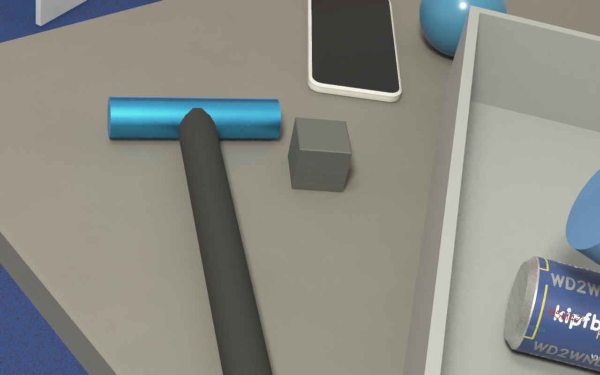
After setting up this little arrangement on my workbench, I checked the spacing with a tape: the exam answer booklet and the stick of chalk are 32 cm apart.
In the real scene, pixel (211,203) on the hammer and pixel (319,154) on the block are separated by 8.2 cm, point to point.
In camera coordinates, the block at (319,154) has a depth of 66 cm.
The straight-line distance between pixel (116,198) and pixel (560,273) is 26.4 cm.
